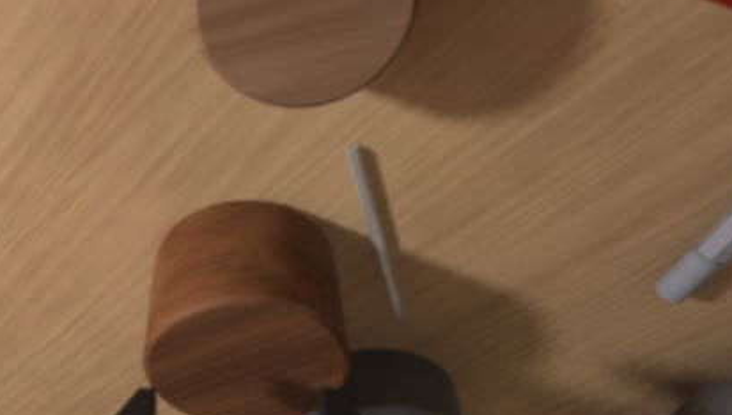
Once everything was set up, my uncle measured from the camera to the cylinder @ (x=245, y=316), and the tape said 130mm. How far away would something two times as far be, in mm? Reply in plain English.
That would be 260 mm.
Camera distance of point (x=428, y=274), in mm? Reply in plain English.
The depth is 174 mm.
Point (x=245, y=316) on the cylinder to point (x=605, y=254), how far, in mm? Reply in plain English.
It comes to 92 mm.
